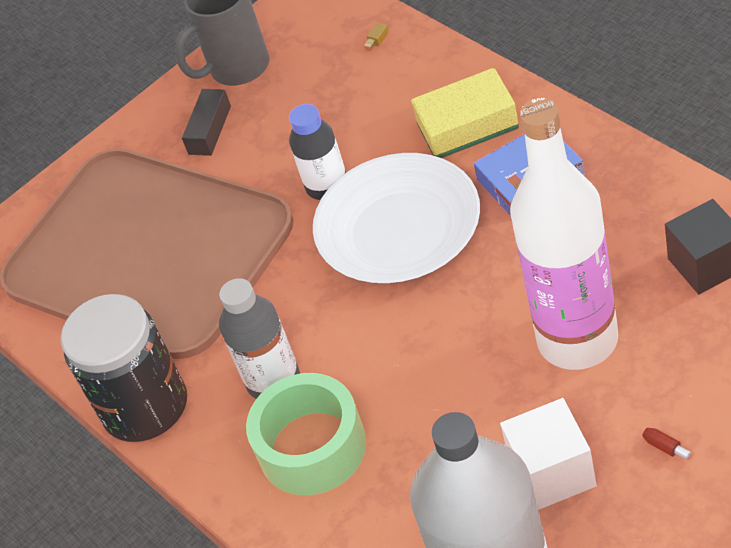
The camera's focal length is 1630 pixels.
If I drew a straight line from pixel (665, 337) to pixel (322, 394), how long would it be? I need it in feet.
Around 1 foot
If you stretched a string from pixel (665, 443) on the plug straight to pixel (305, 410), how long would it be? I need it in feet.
Around 1.1 feet
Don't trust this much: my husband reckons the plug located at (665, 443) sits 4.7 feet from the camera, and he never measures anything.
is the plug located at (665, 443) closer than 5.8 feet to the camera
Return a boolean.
True
